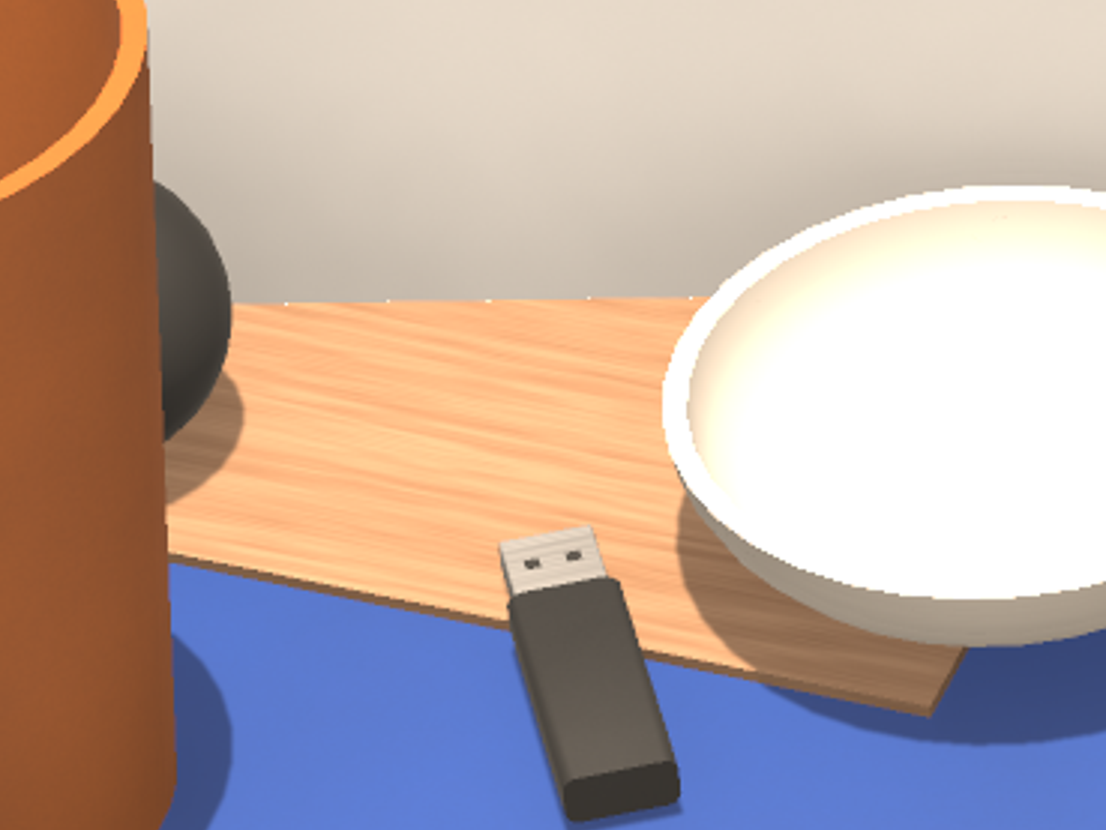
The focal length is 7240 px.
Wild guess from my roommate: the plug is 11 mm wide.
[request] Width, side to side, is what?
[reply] About 15 mm.
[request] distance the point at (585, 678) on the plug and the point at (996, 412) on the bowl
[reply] About 72 mm.
